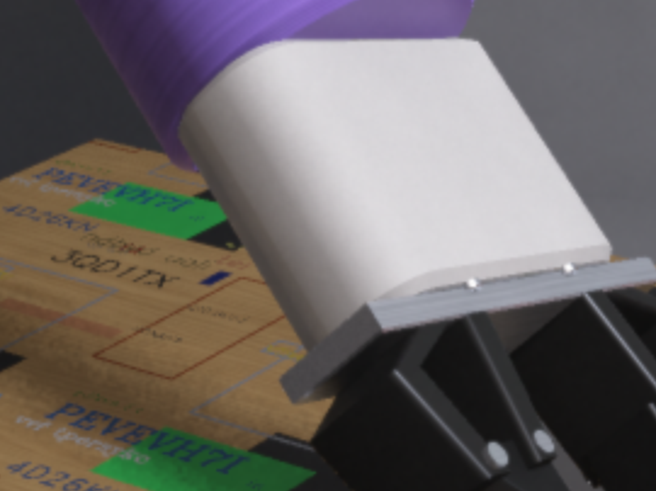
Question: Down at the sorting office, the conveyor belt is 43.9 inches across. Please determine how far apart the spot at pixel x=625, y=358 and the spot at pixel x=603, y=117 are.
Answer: About 134.3 inches.

